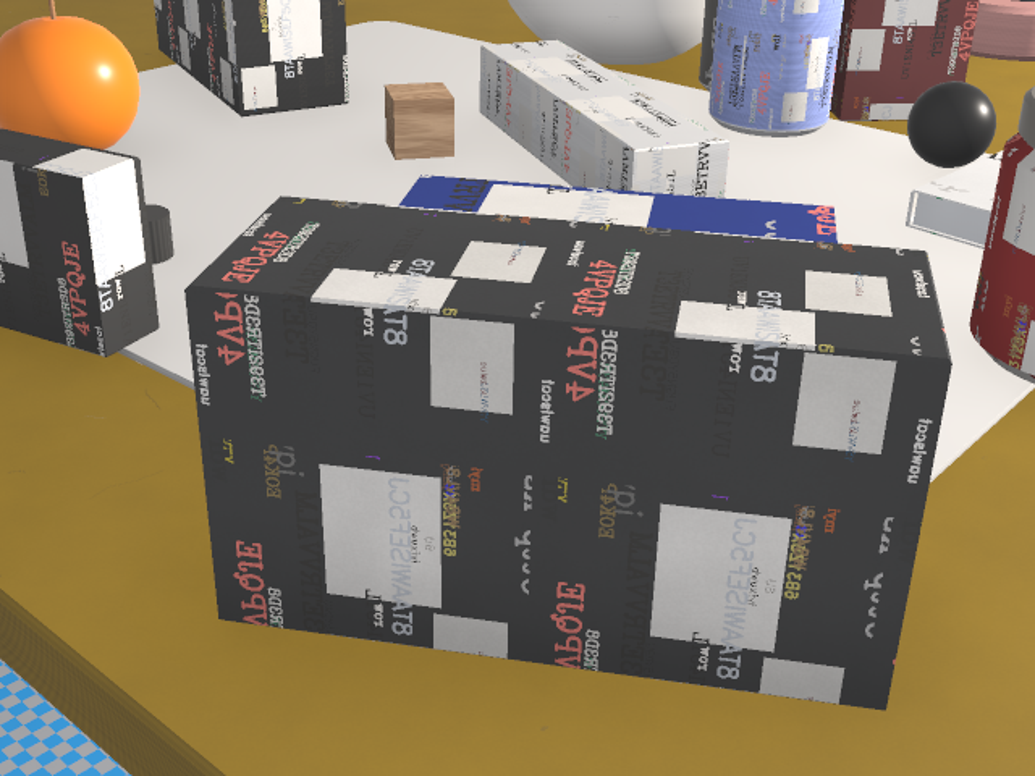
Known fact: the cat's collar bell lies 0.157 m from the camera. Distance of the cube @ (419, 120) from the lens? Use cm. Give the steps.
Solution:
True span ~ 3.4 cm
Endpoints: (385, 121), (453, 121)
Apparent span = 453 - 385 = 68 px
Focal length ~ 1340 px
Distance = focal length * true span / apparent span = 1340 * 3.4 / 68 = 67.0 cm
